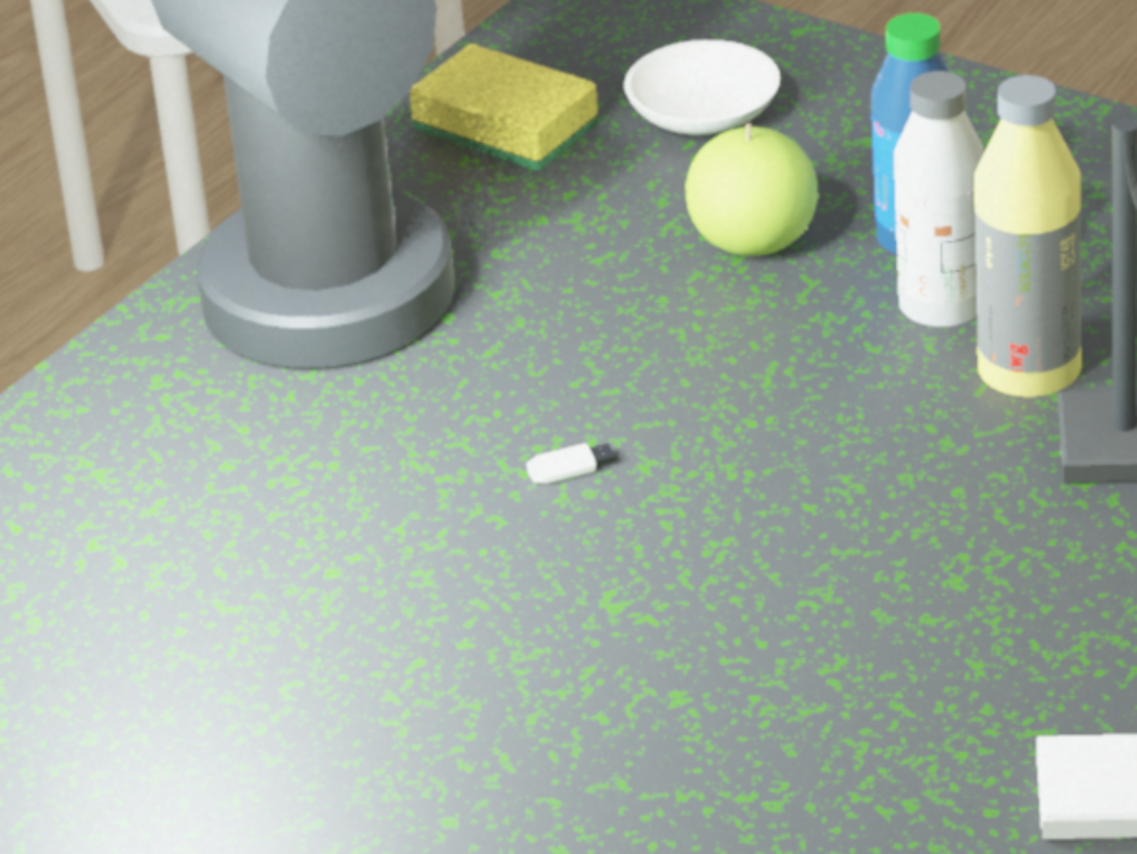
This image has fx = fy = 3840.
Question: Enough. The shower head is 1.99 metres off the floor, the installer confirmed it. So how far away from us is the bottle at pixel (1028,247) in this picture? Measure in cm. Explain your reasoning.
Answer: Actual size ≈ 5.5 cm
Edges: (976, 235), (1080, 235)
Size in the image = 1080 - 976 = 104 px
Depth = focal length · actual size / size in the image = 3840 · 5.5 / 104 = 203.1 cm
